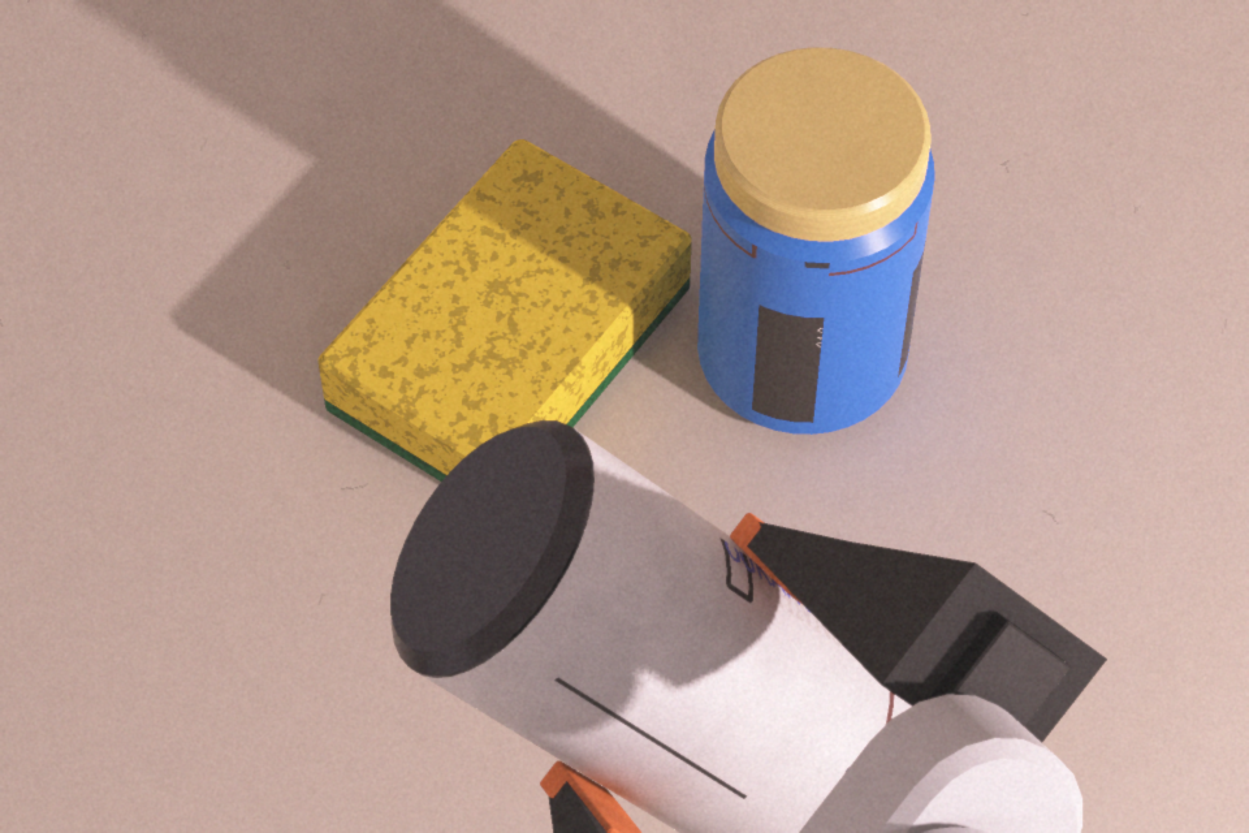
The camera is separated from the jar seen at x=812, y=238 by 86 centimetres.
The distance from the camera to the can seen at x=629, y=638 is 66 centimetres.
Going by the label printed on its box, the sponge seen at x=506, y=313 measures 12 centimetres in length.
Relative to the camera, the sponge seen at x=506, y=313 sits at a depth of 100 centimetres.
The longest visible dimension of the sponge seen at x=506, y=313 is 12 centimetres.
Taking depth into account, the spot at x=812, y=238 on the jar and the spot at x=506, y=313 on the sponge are 13 centimetres apart.
